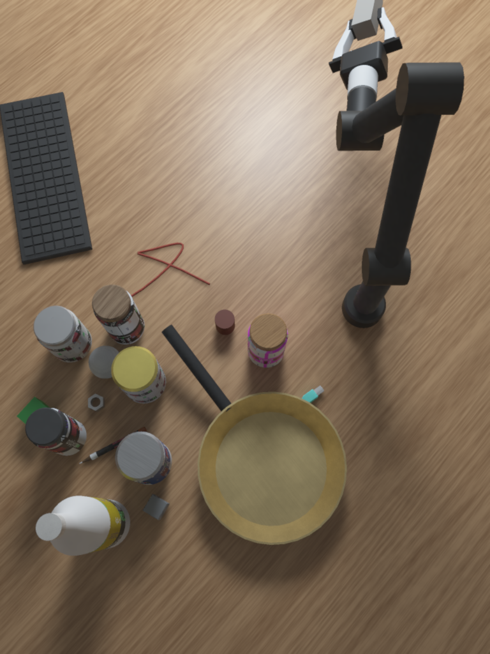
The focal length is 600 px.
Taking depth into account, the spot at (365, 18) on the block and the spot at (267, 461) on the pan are 29.7 in apart.
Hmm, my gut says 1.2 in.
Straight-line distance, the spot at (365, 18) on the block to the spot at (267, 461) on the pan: 29.7 in.
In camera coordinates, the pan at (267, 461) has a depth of 39.4 in.
